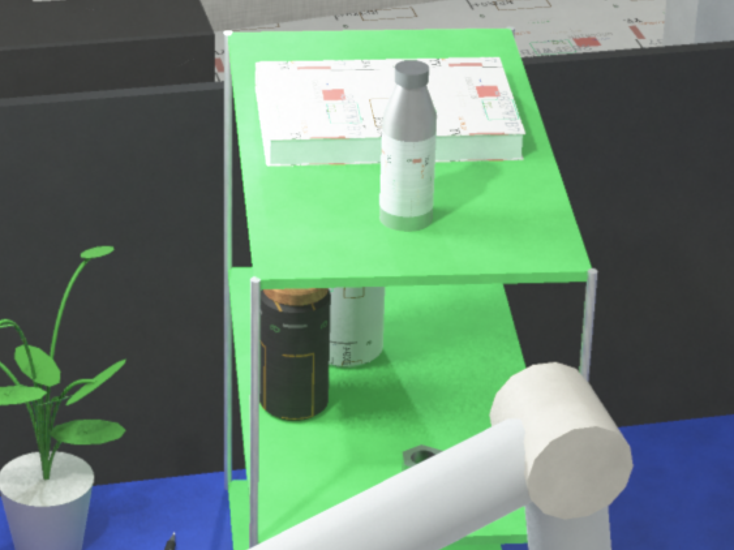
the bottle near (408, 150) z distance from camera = 7.2 feet
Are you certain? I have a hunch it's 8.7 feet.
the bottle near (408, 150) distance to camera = 7.2 feet
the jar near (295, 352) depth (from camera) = 8 feet
